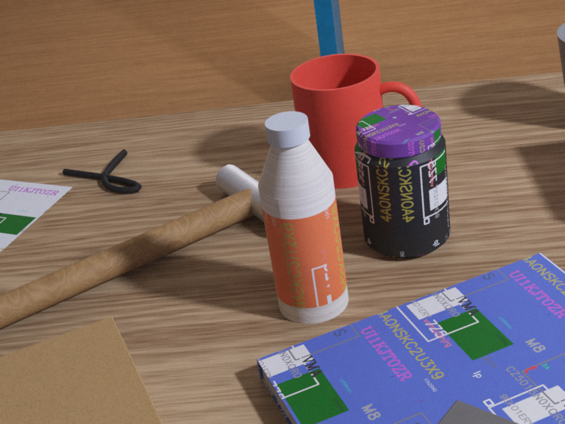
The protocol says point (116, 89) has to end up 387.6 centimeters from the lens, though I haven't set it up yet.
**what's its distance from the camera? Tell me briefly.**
Point (116, 89) sits 292.9 centimeters from the camera.

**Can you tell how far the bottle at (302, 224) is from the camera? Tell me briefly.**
The range from the camera to the bottle at (302, 224) is 65.9 centimeters.

